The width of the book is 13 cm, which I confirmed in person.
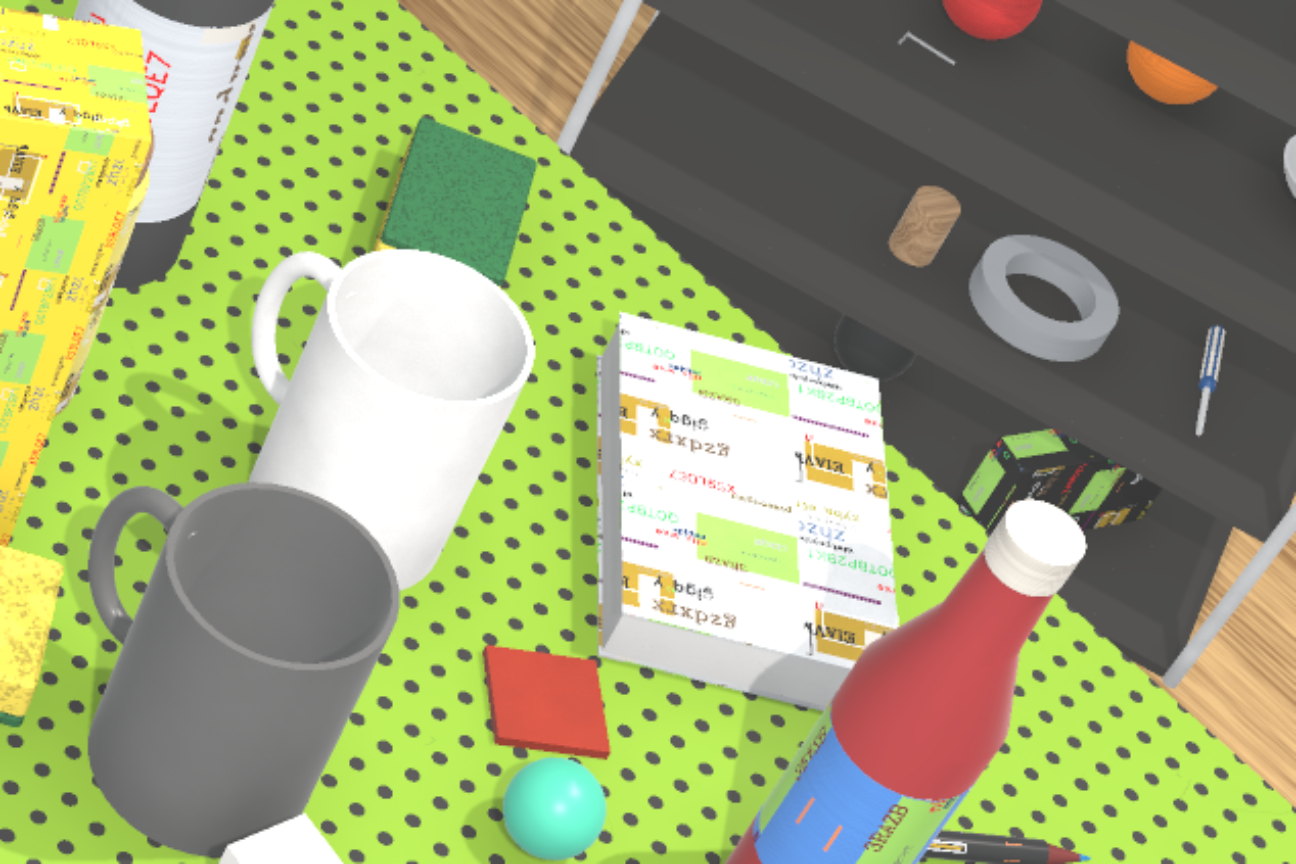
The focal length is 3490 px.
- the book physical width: 13 cm
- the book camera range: 148 cm
